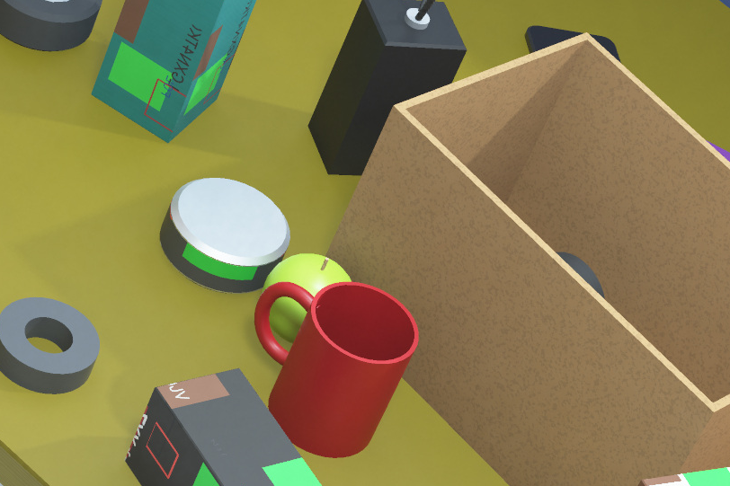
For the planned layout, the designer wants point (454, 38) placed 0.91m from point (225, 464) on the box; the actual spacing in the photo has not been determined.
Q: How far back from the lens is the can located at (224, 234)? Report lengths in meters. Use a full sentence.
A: Relative to the camera, the can located at (224, 234) sits at a depth of 2.05m.
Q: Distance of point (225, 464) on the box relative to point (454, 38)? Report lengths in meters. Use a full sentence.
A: A string stretched from point (225, 464) on the box to point (454, 38) would measure 0.43m.
